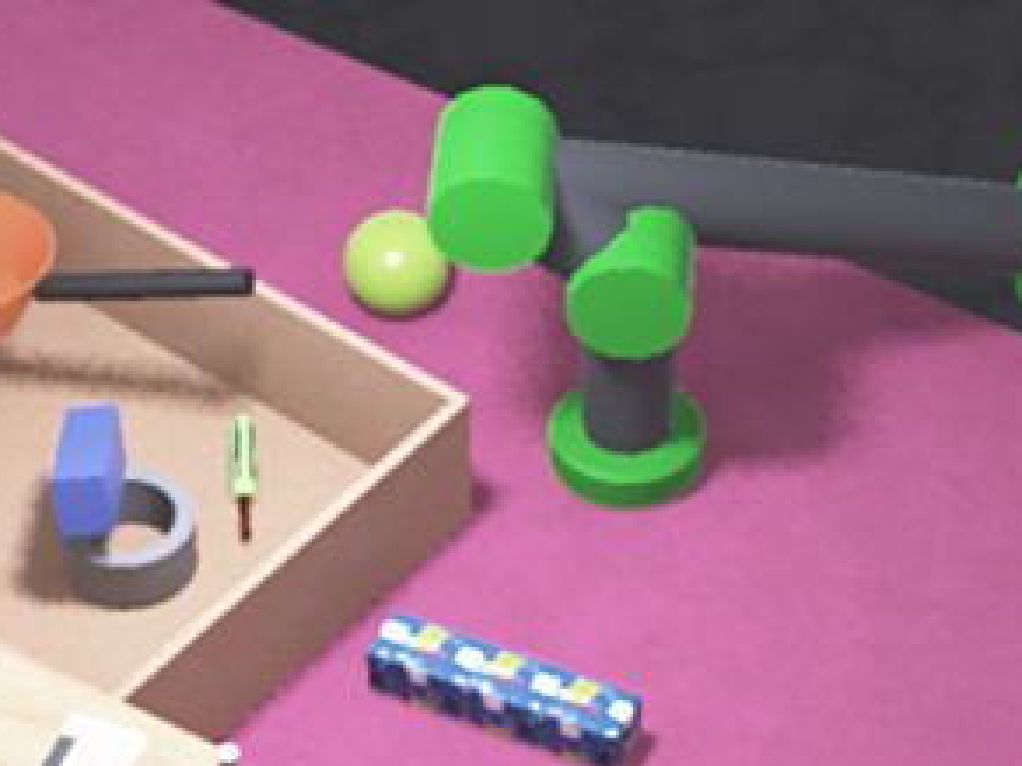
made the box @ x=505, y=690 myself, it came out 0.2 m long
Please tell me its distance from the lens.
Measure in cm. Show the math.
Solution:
Physical span: about 20.0 cm (your figure)
Edges: (374, 645), (635, 737)
Apparent span = sqrt((635 - 374)^2 + (737 - 645)^2) = 277 px
Focal length: about 4430 px
Distance from the camera = focal length * physical span / apparent span = 4430 * 20.0 / 277 = 319.9 cm
